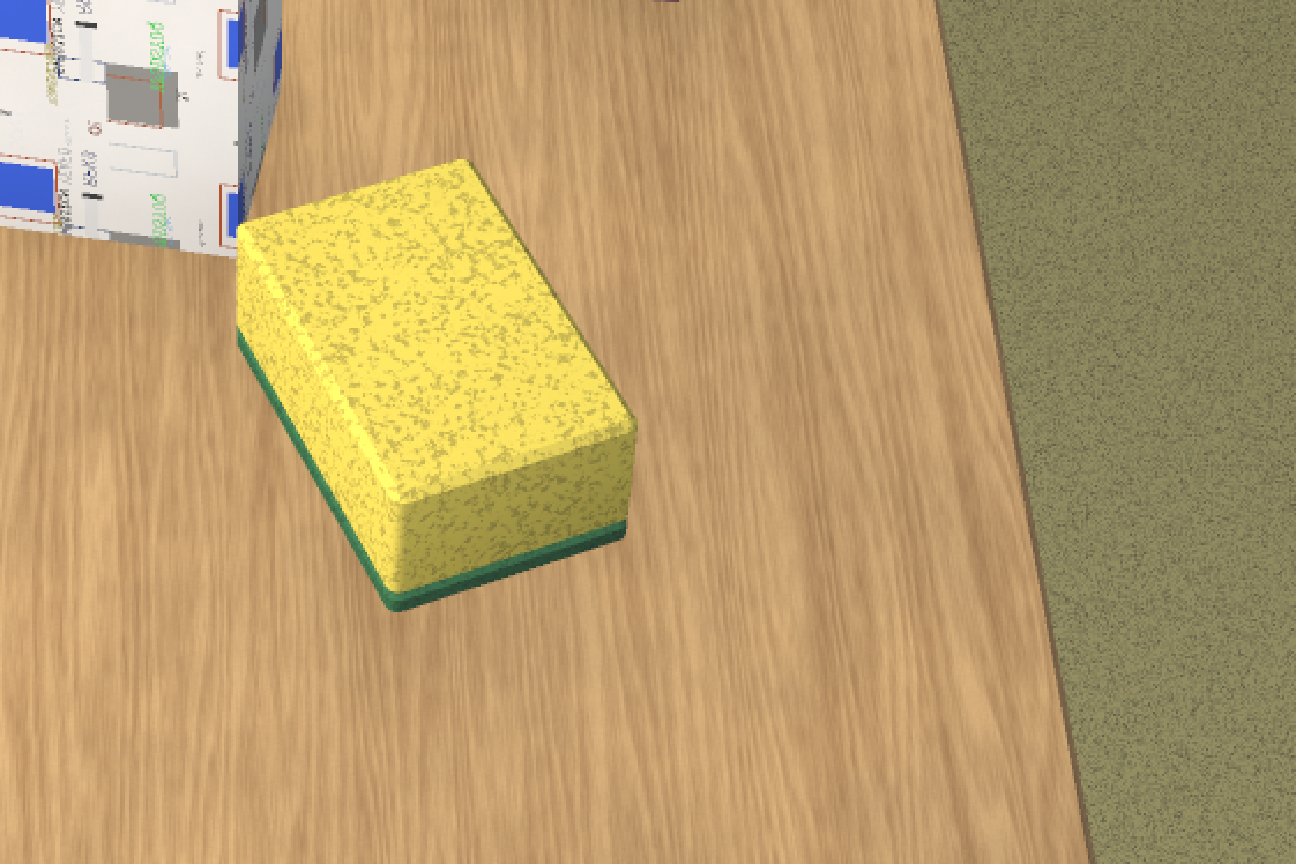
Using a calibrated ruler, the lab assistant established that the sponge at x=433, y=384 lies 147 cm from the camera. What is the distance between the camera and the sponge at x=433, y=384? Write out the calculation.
Depth = 147.0 cm (your figure)
So the depth is 147.0 cm.
